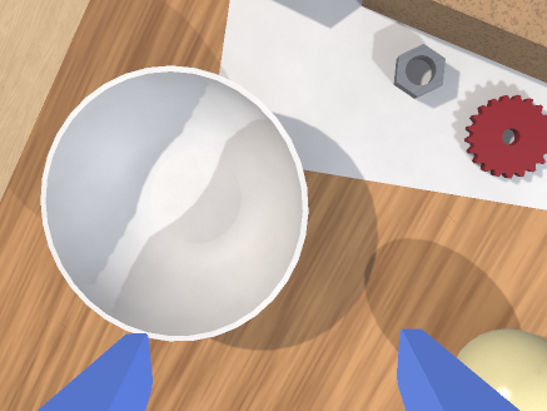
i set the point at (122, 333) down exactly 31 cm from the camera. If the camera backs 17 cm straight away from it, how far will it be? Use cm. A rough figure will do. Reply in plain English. That would be 48 cm.
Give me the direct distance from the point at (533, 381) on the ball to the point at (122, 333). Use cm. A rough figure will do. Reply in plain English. 23 cm
